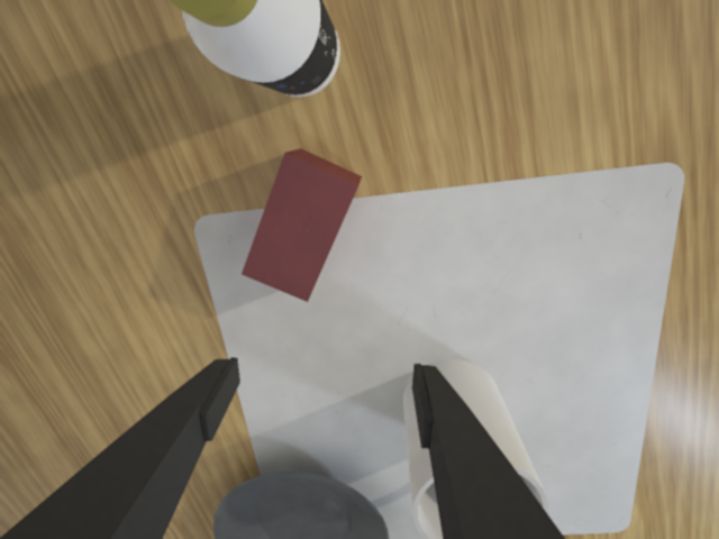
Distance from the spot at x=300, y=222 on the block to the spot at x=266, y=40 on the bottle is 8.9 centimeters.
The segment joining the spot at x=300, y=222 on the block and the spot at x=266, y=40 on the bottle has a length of 8.9 centimeters.
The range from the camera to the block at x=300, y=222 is 19.4 centimeters.
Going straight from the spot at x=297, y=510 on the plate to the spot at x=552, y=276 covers 26.7 centimeters.
